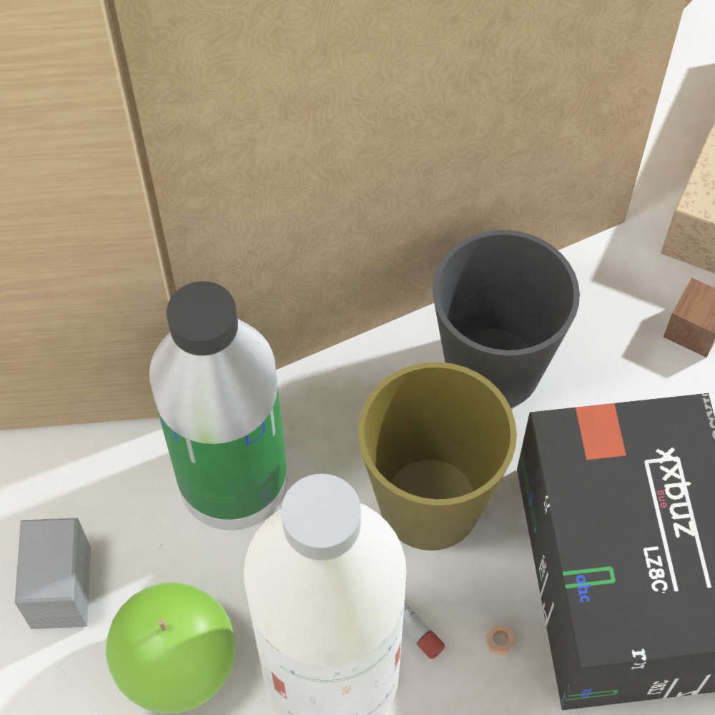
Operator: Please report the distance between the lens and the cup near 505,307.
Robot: About 0.812m from the camera.
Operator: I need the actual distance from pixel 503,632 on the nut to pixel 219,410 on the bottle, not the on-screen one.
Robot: roughly 0.196m
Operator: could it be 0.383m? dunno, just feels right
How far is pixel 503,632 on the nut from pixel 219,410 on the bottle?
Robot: Looks like 0.196m.
